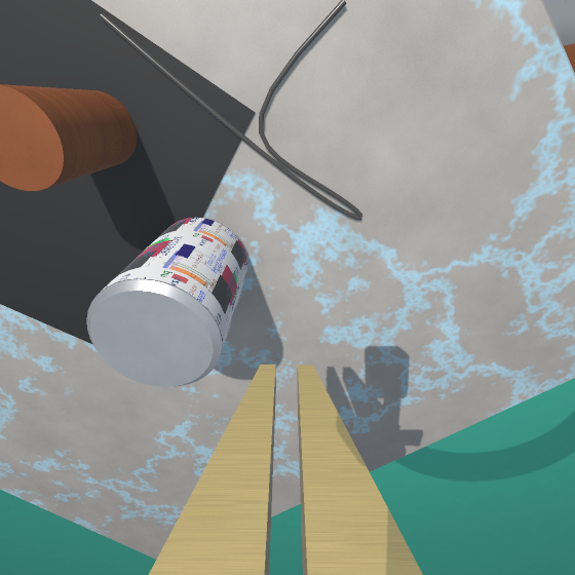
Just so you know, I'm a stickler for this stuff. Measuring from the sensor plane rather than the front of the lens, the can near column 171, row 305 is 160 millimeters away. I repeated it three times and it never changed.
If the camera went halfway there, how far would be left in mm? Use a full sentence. It works out to 80 millimeters.
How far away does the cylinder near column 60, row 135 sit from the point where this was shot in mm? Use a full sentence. The distance from the camera to the cylinder near column 60, row 135 is 151 millimeters.
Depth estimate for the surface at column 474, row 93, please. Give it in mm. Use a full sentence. Measured from the camera, the surface at column 474, row 93 is 204 millimeters away.
